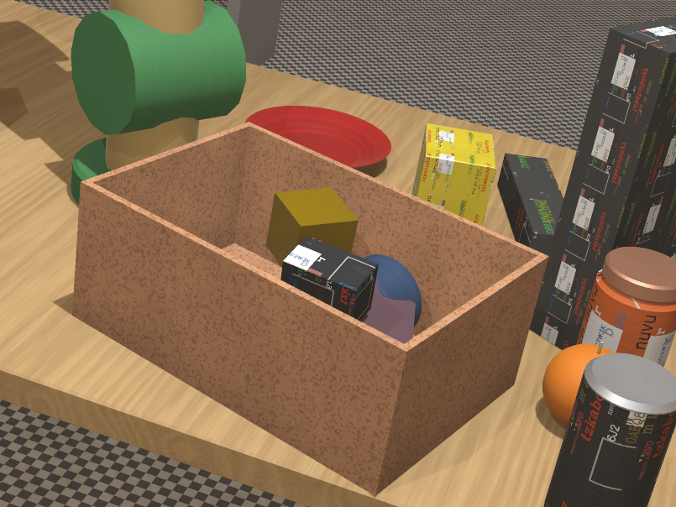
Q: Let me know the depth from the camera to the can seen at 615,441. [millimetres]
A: Around 799 millimeters
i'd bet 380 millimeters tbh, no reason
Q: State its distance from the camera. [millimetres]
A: Around 799 millimeters
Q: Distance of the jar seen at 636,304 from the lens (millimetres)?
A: Around 958 millimeters
